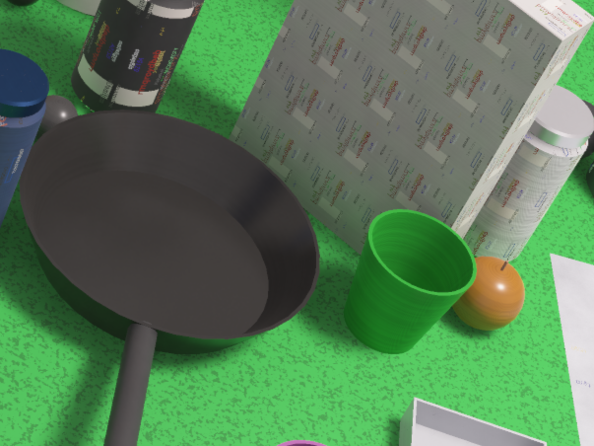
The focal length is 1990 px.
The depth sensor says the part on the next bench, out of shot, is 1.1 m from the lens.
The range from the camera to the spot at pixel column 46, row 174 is 1.5 m.
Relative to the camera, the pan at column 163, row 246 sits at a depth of 1.5 m.
